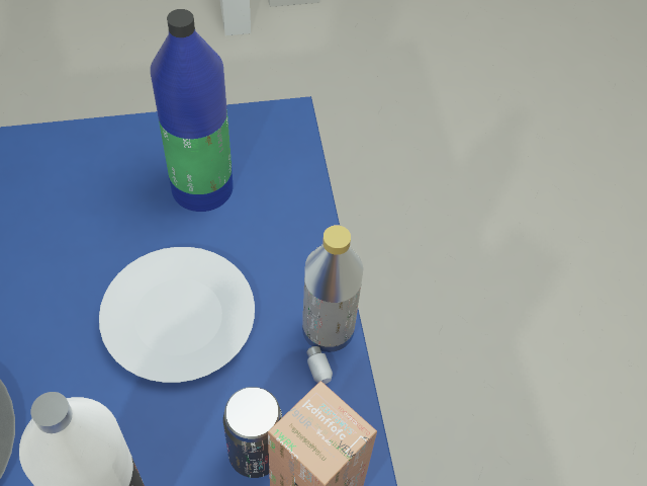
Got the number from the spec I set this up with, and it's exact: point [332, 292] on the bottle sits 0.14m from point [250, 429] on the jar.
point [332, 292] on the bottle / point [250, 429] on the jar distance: 0.14m
